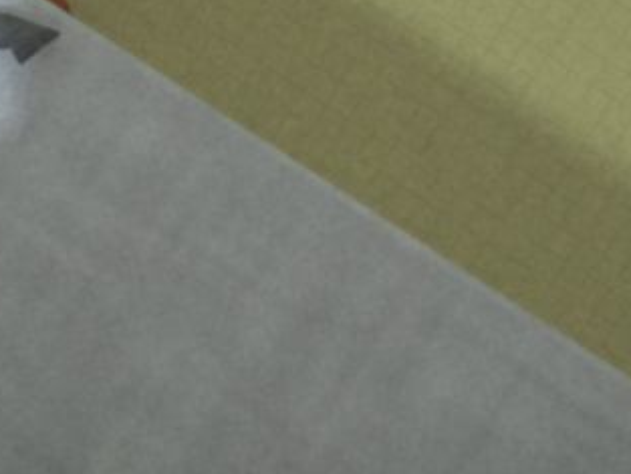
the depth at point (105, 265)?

The distance between the lens and point (105, 265) is 5.3 inches.

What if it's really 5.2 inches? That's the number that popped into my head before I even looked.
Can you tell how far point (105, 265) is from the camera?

The range from the camera to point (105, 265) is 5.3 inches.

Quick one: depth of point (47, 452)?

The range from the camera to point (47, 452) is 5.3 inches.

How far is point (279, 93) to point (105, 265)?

Taking depth into account, point (279, 93) and point (105, 265) are 27.6 inches apart.

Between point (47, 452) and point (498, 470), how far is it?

Going straight from point (498, 470) to point (47, 452) covers 3.5 inches.

